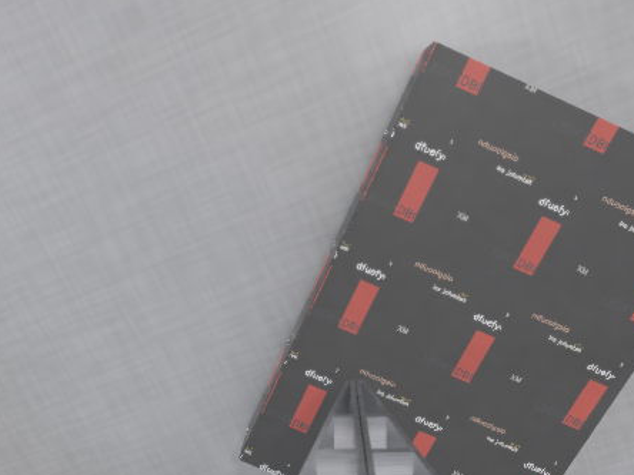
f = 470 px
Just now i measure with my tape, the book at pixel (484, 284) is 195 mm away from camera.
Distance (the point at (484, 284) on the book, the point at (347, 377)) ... 70 mm
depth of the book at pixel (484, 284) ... 195 mm
